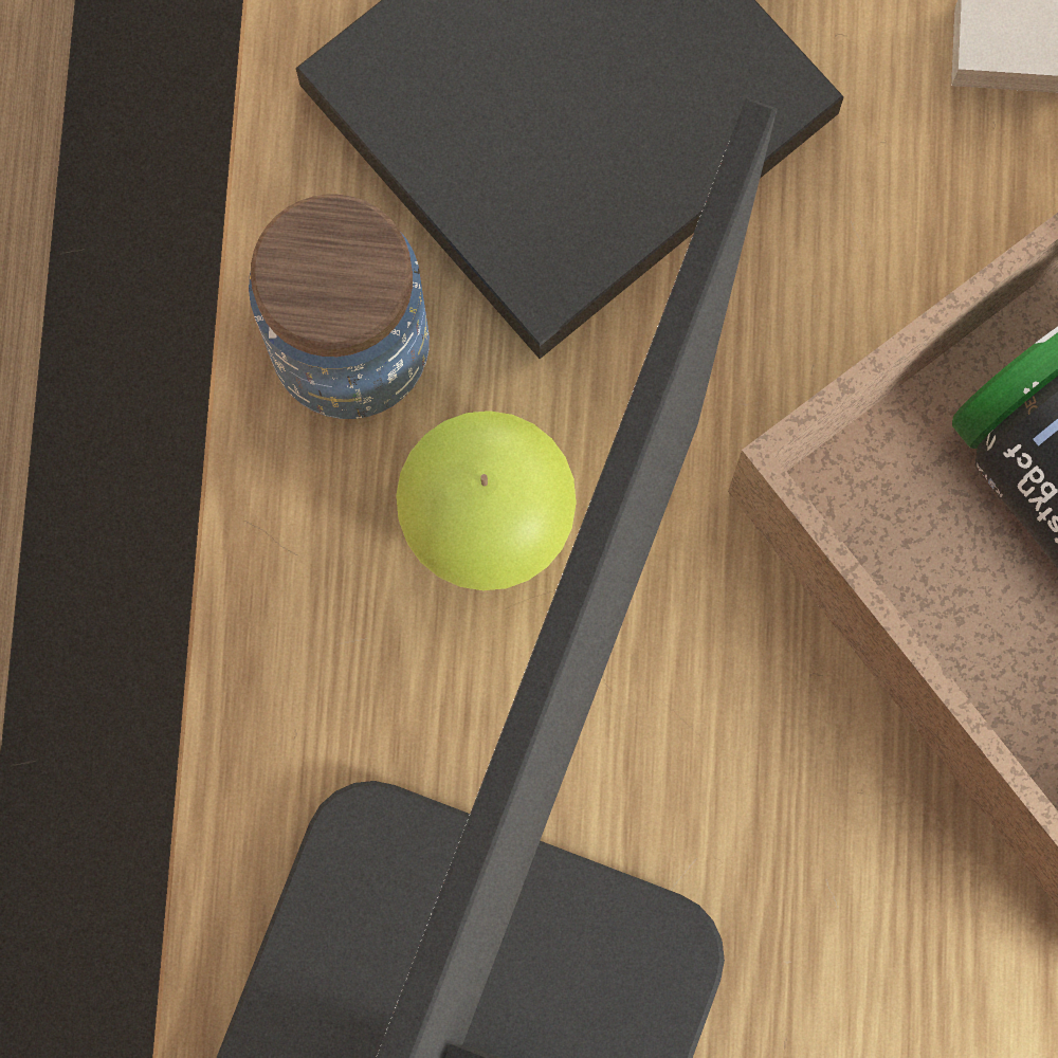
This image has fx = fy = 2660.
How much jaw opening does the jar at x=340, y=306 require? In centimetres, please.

Approx. 6.3 cm

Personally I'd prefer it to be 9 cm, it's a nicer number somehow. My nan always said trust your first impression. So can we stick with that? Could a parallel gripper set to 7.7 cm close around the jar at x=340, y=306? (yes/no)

Yes

